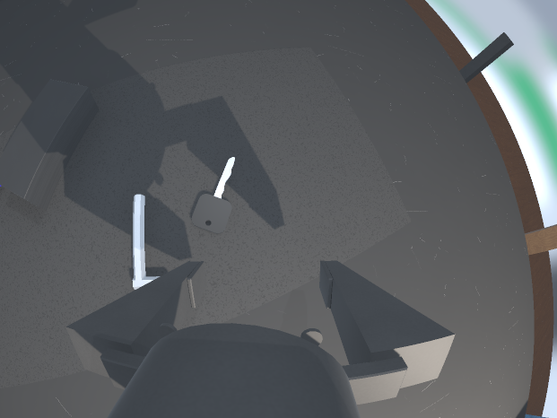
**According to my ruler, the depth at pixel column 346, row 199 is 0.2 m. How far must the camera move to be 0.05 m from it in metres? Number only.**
0.15

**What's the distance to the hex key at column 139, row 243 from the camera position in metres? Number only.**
0.142

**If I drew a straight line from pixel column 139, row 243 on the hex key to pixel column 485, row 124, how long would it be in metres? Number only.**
0.544

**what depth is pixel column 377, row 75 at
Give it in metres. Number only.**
0.265

